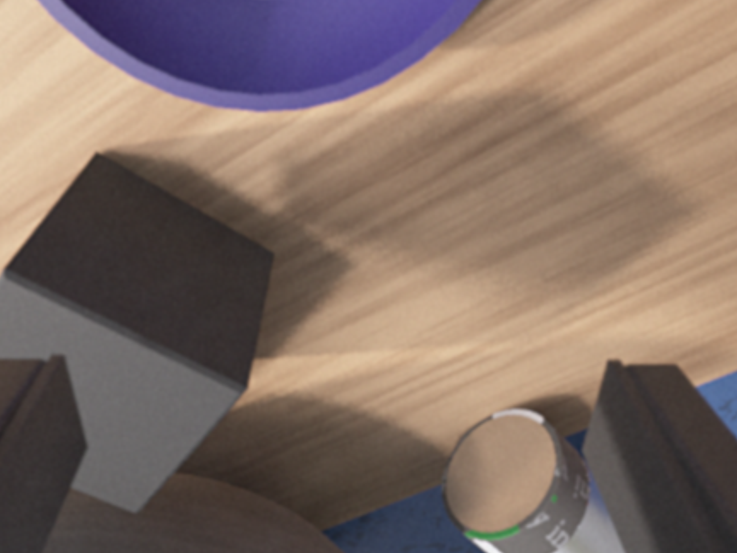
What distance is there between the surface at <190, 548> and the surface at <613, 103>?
approx. 11.9 centimetres
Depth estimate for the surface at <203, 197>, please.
approx. 13.3 centimetres
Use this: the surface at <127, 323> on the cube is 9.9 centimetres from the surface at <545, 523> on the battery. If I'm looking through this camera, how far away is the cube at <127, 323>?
approx. 10.1 centimetres
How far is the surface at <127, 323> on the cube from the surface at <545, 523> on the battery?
9.9 centimetres
